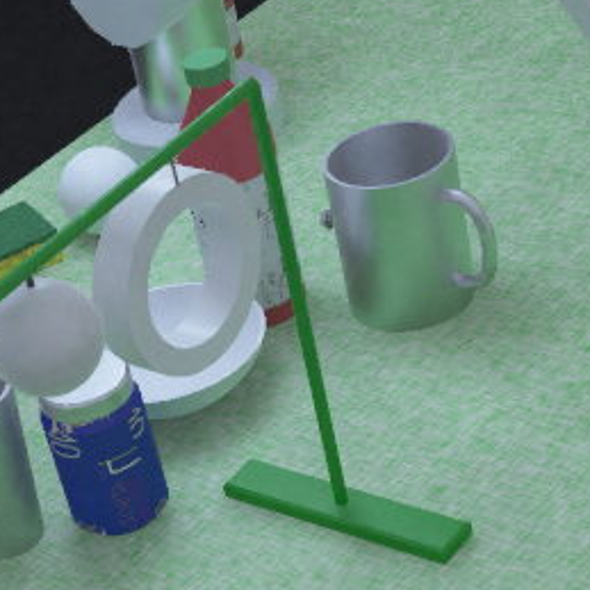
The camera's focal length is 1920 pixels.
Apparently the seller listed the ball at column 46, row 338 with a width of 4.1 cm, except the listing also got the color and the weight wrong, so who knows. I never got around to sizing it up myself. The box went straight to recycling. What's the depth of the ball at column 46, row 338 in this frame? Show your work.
Physical span ≈ 5.5 cm
Opposite edges: (4, 380), (88, 296)
Span in pixels = √((88 - 4)² + (380 - 296)²) = 119 px
Distance from the camera = focal length × physical span / span in pixels = 1920 × 5.5 / 119 = 88.7 cm
